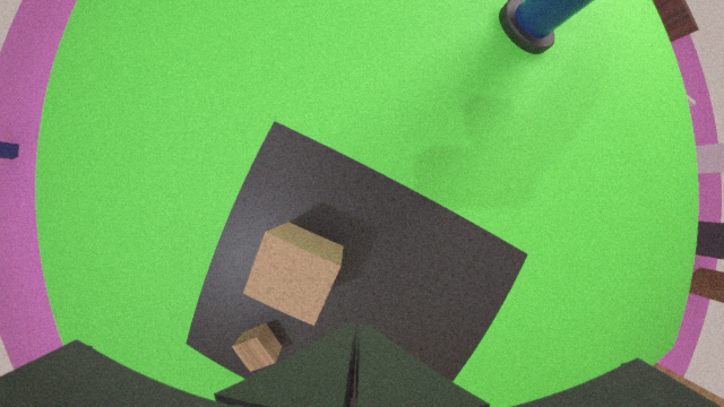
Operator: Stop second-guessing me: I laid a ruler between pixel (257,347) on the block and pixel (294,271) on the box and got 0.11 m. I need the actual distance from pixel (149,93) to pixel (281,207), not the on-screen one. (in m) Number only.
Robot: 0.22
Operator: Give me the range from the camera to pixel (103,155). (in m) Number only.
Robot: 0.231
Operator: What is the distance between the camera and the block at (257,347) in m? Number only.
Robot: 0.215
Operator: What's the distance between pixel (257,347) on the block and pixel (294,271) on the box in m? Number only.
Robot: 0.11
